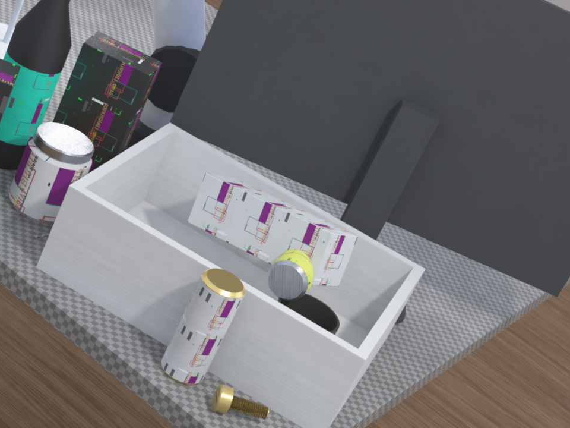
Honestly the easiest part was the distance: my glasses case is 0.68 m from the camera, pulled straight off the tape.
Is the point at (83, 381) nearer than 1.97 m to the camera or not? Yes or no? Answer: No.
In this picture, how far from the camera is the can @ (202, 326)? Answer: Around 1.51 m.
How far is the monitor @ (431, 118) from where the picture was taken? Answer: Around 1.81 m.
